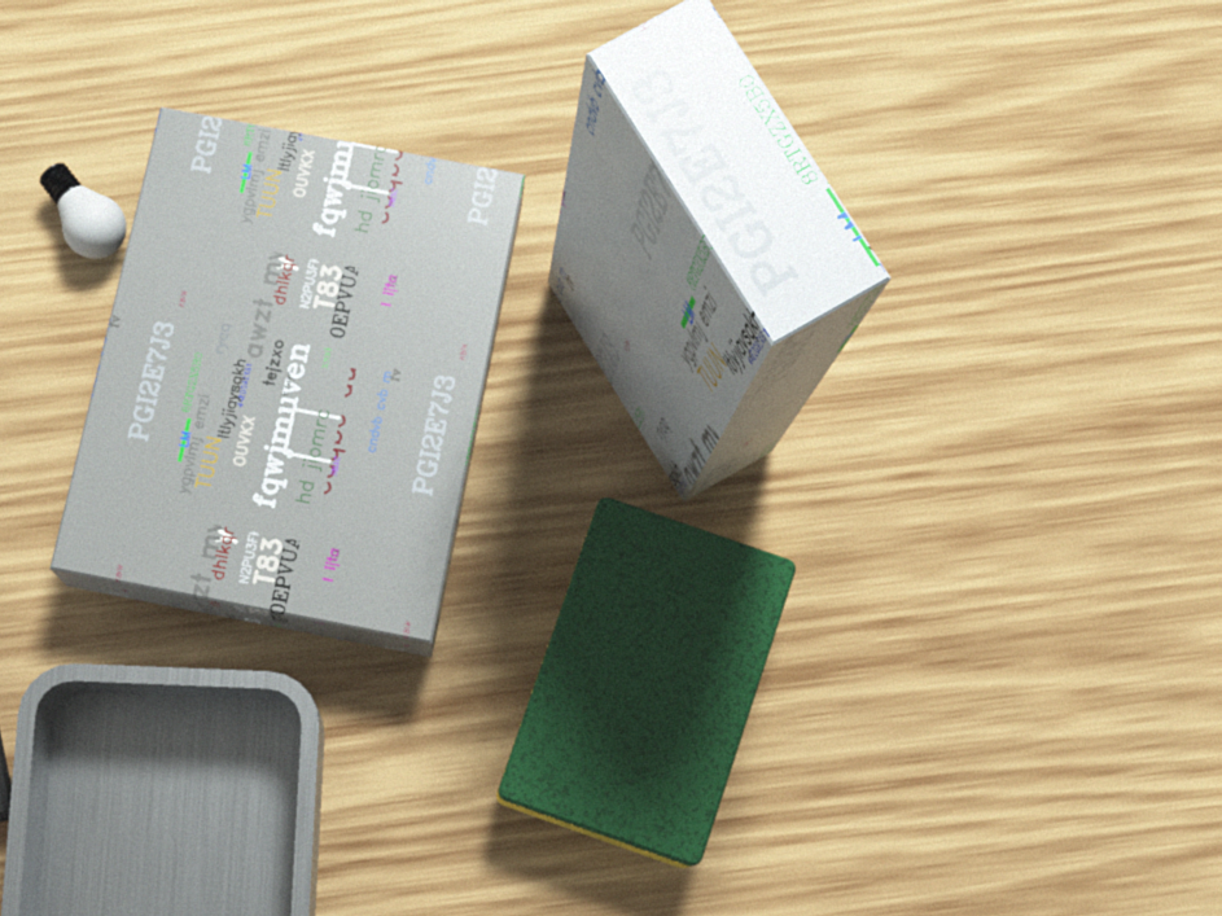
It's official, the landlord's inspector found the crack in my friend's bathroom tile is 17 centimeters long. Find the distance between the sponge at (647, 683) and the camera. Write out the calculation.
Real size ≈ 11.0 cm
Edge pixels: (595, 837), (701, 528)
Size in the image = √((701 − 595)² + (837 − 528)²) = 327 px
Focal length ≈ 1880 px
Depth = focal length × real size ÷ size in the image = 1880 × 11.0 ÷ 327 = 63.2 cm
